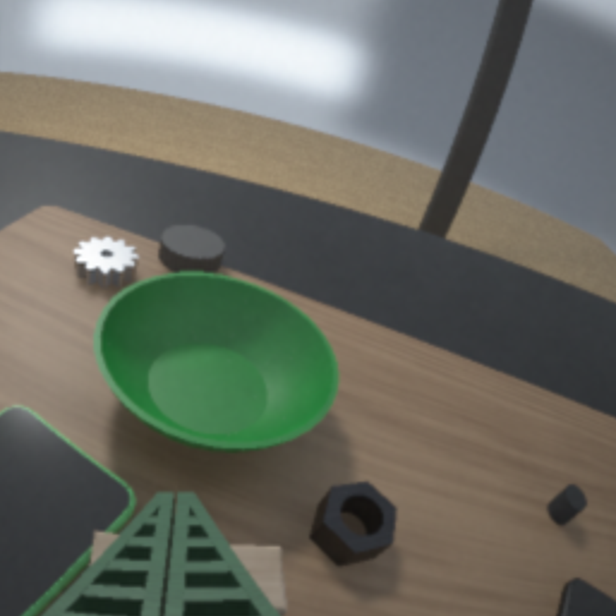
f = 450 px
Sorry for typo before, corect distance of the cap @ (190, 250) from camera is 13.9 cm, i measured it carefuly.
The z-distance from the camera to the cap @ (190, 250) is 13.9 cm.
